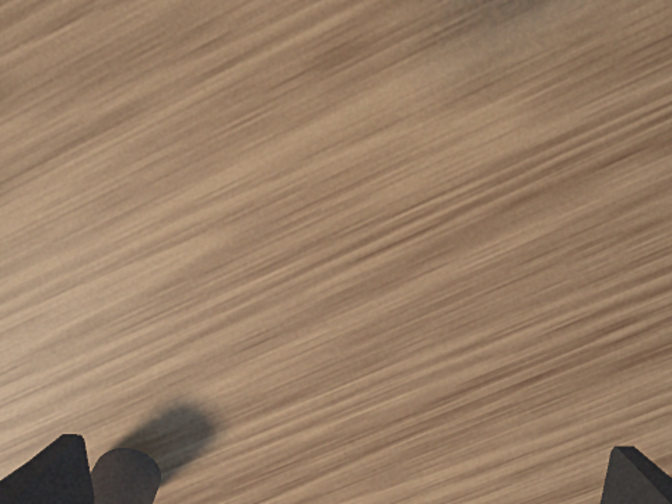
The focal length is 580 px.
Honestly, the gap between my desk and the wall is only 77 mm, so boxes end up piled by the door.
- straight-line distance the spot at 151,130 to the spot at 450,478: 171 mm
